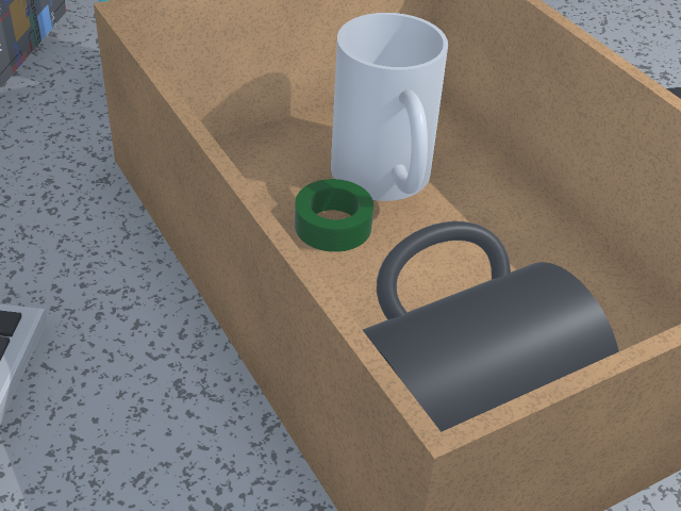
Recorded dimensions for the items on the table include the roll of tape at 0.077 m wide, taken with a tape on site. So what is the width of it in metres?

0.077

